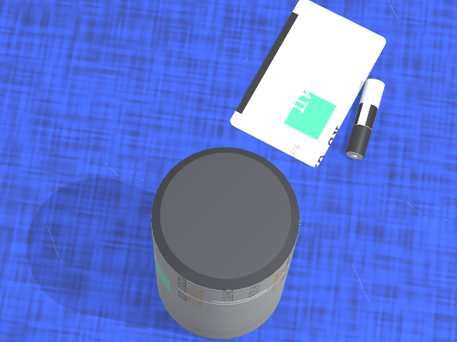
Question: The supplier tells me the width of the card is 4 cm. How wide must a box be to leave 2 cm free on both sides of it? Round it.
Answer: It works out to 8 cm.

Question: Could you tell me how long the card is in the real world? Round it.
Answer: 6 cm.

